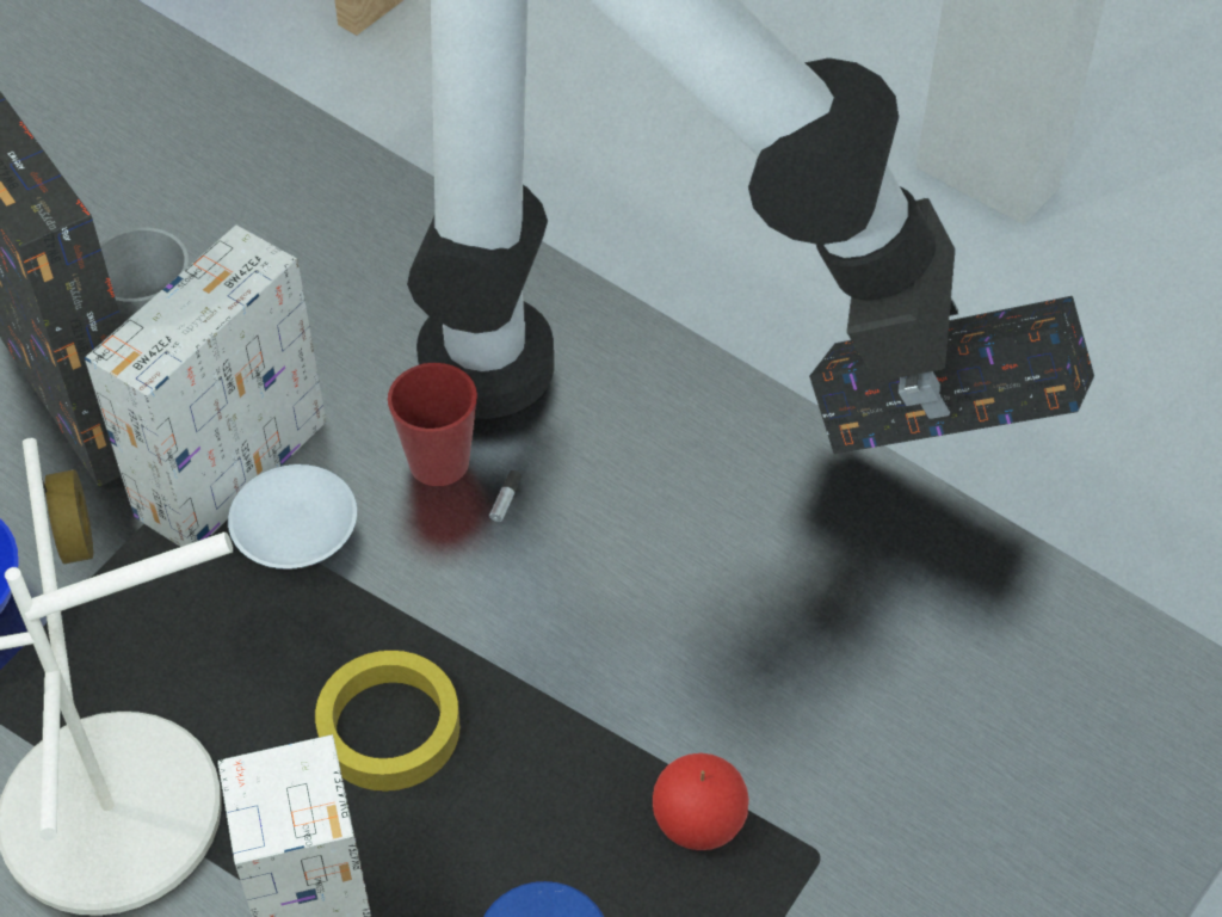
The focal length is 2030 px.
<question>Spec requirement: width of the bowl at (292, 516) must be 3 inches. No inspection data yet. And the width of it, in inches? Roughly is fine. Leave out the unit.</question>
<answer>4</answer>
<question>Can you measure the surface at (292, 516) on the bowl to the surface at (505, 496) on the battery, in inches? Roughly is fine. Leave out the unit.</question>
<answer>6</answer>
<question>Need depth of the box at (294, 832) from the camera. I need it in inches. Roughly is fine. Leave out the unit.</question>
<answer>46</answer>
